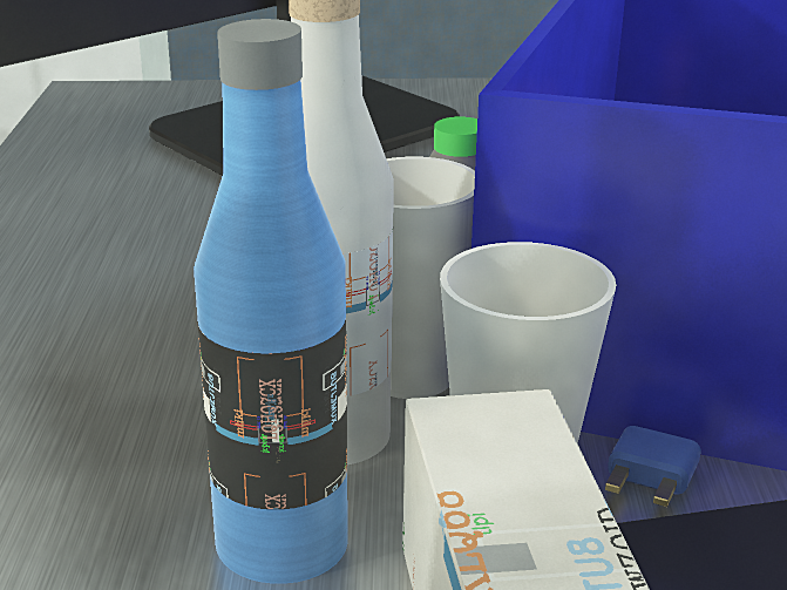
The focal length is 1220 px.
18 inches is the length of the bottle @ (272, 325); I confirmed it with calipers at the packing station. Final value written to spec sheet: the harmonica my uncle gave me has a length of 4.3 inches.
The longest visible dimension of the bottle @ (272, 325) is 18 inches.
